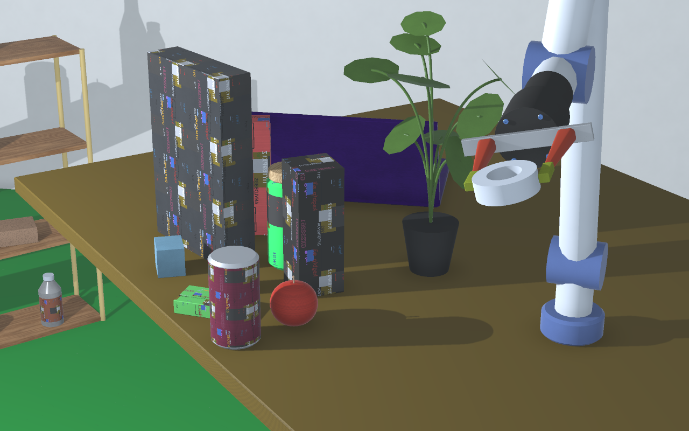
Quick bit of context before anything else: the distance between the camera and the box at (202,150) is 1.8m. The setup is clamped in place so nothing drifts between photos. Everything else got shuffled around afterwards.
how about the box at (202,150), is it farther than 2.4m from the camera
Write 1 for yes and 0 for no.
0
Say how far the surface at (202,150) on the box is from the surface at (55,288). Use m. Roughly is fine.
Around 1.7m
